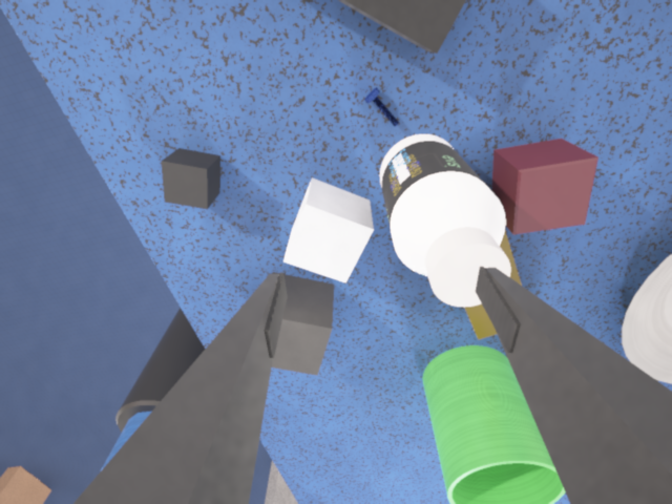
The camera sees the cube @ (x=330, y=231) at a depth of 21.1 cm.
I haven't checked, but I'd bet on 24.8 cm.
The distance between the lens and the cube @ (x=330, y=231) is 21.1 cm.
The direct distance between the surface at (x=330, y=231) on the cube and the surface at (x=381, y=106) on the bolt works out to 7.8 cm.
